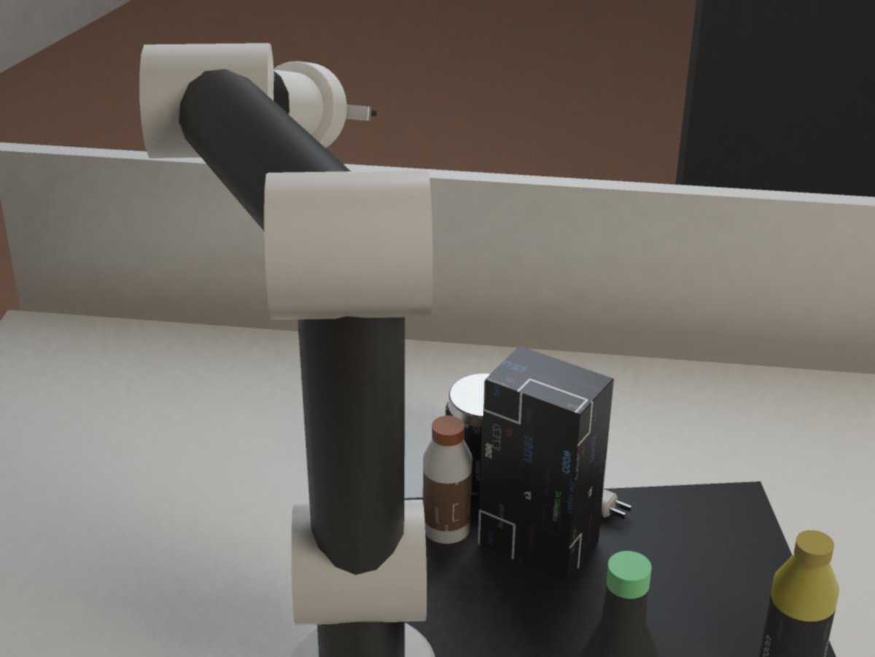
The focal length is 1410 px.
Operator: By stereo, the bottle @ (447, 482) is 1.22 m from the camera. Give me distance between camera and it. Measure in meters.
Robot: 1.22 m.
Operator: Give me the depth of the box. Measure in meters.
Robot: Roughly 1.17 m.
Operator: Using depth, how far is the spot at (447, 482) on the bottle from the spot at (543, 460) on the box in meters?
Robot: Roughly 0.1 m.
